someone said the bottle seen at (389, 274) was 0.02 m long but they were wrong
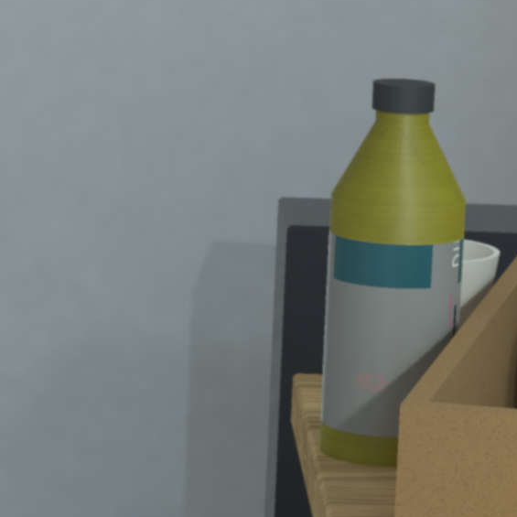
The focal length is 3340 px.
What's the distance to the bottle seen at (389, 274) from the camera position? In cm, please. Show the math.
True size ~ 18.7 cm
Edges: (385, 467), (404, 78)
Size in pixels = sqrt((404 - 385)**2 + (467 - 78)**2) = 389 px
Depth = focal length * true size / size in pixels = 3340 * 18.7 / 389 = 160.6 cm
